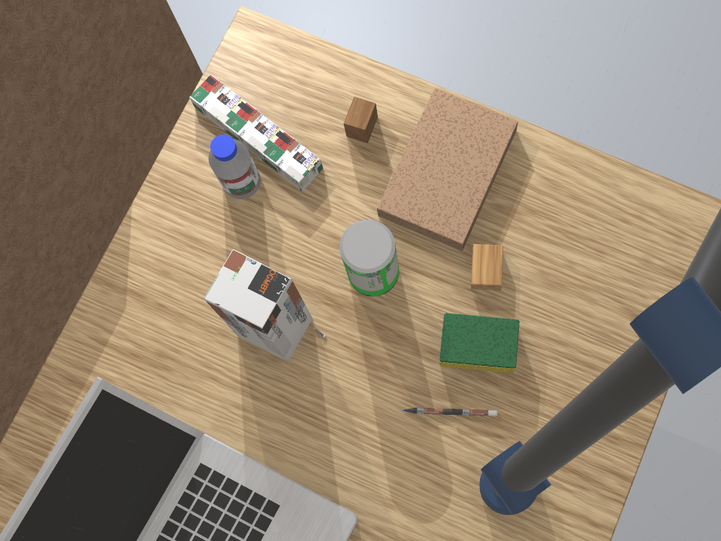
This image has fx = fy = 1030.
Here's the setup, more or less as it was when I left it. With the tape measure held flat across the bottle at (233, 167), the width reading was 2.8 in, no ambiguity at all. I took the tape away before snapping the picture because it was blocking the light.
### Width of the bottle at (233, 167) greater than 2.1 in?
yes

